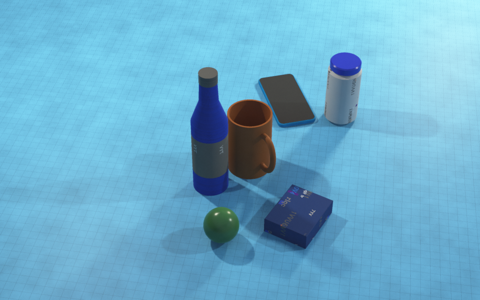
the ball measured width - 0.2 ft
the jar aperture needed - 0.2 ft
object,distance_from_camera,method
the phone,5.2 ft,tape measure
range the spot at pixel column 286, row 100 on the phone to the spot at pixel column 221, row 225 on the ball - 1.3 ft
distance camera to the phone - 5.2 ft
